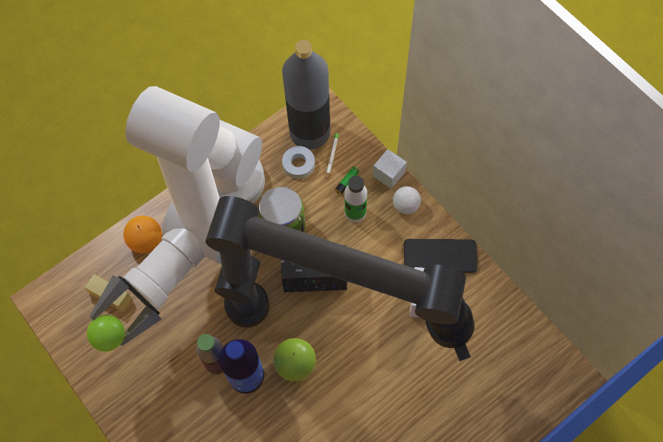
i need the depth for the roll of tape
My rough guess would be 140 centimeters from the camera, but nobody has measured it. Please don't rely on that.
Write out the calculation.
Real size ≈ 6.6 cm
Edge pixels: (282, 162), (314, 162)
Size in the image = 314 − 282 = 32 px
Focal length ≈ 860 px
Depth = focal length × real size / size in the image = 860 × 6.6 / 32 = 177.4 cm
